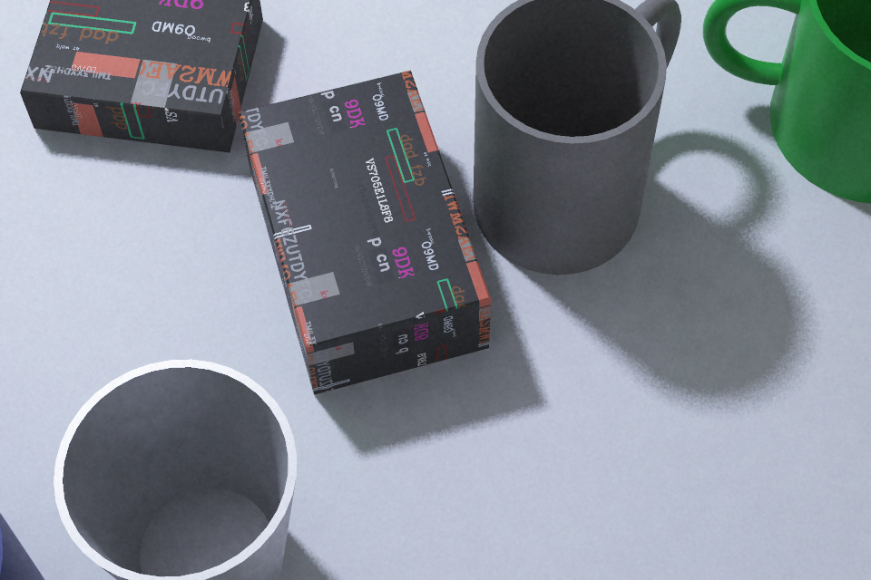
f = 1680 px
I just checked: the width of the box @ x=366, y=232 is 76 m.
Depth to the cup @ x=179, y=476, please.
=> 650 millimeters.
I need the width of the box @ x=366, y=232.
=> It looks closer to 76 millimeters, so I'd double-check that 76 m.
